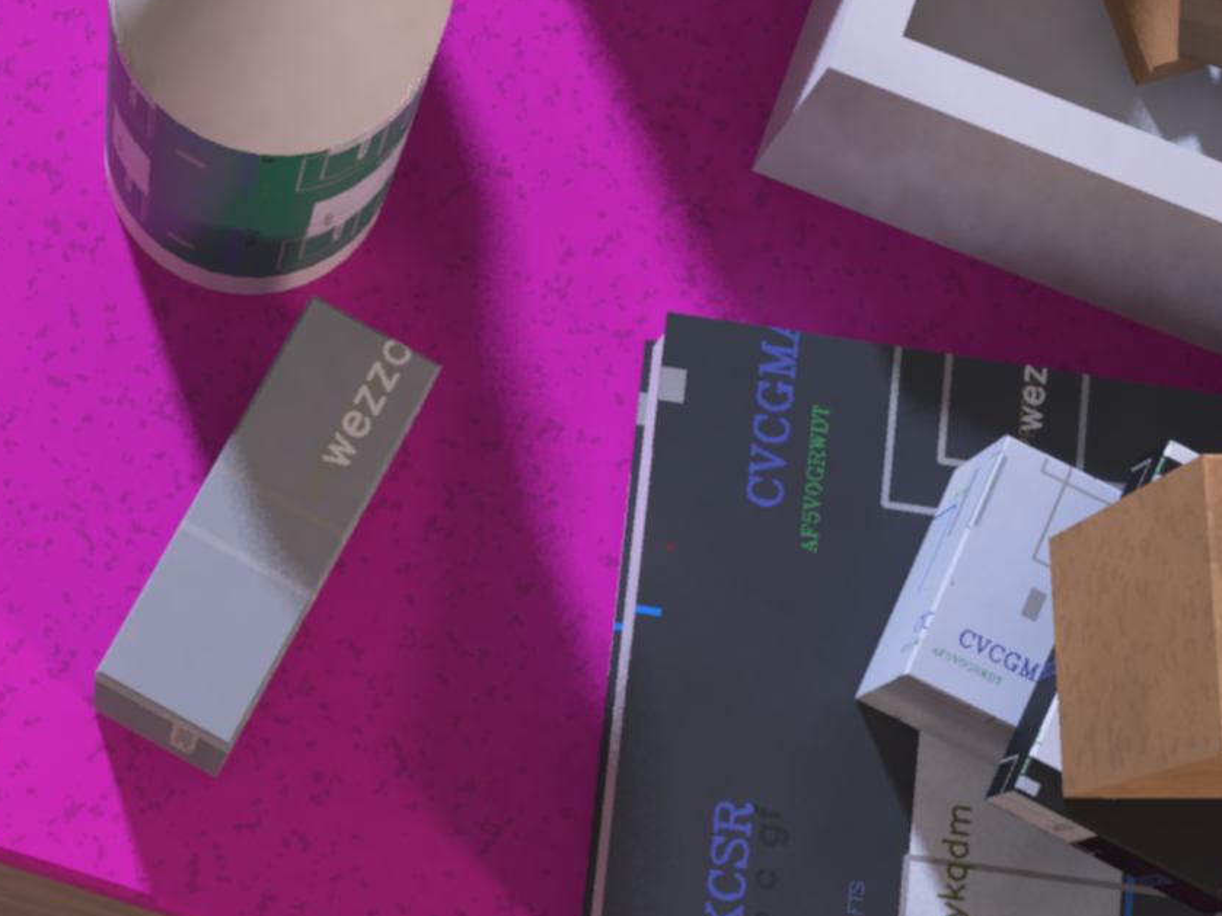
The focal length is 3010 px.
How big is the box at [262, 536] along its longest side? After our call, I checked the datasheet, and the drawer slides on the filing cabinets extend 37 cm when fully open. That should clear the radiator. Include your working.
Depth: about 62.7 cm
Edges: (147, 739), (375, 329)
Span in the image = sqrt((375 - 147)^2 + (739 - 329)^2) = 469 px
Actual span = depth * span in the image / focal length = 62.7 * 469 / 3010 = 9.8 cm
